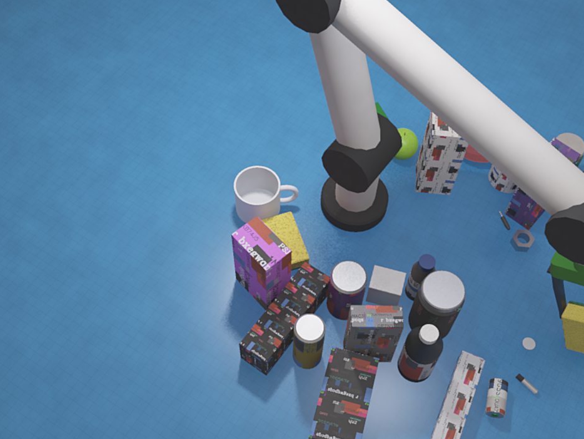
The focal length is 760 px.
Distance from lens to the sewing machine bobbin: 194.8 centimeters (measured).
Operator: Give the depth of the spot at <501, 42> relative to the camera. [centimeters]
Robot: roughly 177.9 cm
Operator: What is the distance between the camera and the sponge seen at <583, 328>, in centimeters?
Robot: roughly 131.2 cm
